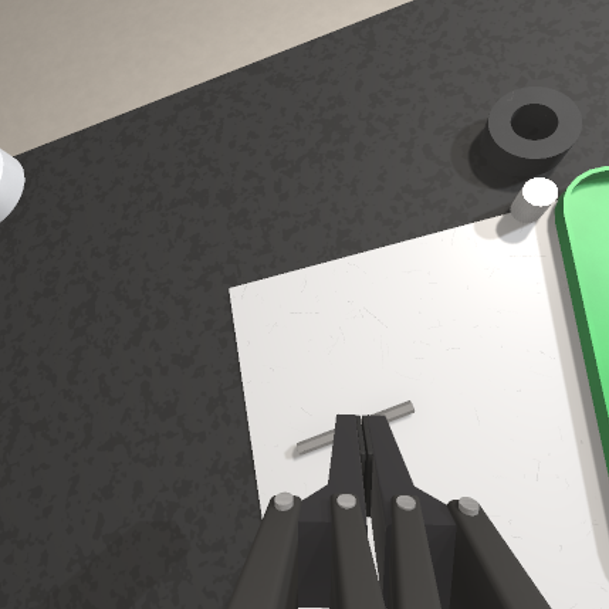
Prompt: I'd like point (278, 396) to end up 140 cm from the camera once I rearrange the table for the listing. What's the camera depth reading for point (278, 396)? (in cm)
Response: ~23.2 cm.

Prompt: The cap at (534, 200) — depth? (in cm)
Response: ~20.9 cm.

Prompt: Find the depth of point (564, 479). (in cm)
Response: ~17.7 cm.

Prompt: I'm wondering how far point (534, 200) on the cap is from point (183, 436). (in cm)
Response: ~29.1 cm.

